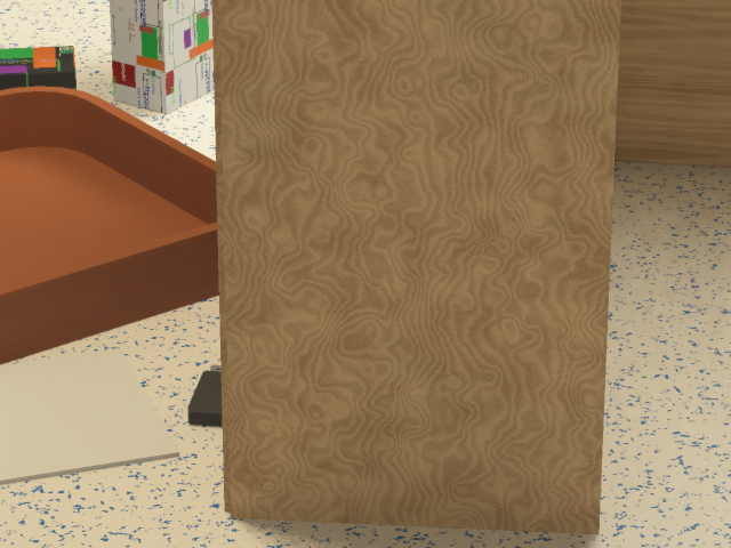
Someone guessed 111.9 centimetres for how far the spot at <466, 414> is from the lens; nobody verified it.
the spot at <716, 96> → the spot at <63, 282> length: 39.3 centimetres
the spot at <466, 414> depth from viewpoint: 115.9 centimetres
